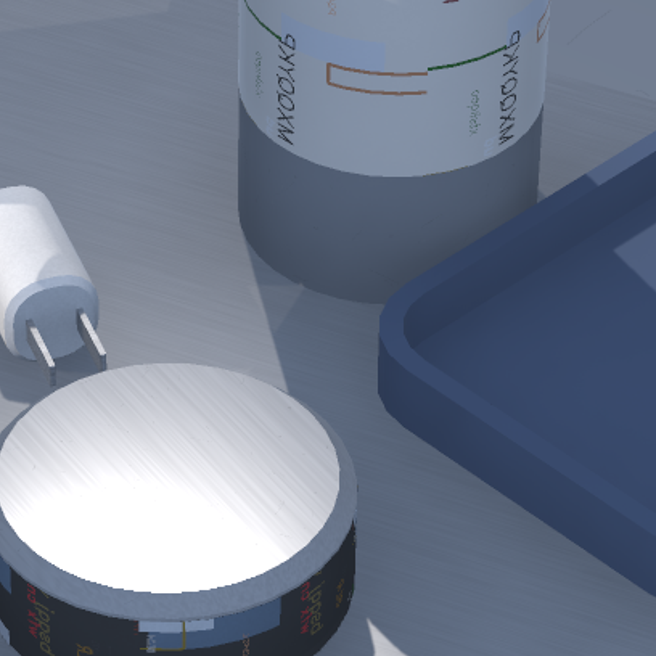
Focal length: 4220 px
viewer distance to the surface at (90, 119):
1101 mm
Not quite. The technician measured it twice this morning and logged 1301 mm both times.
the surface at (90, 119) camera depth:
1301 mm
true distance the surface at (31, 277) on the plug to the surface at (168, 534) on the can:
127 mm
